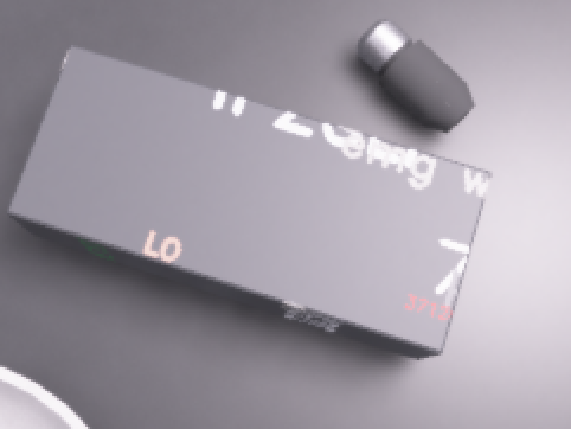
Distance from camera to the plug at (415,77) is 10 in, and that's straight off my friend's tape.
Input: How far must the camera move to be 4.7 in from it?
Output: 5.3 in
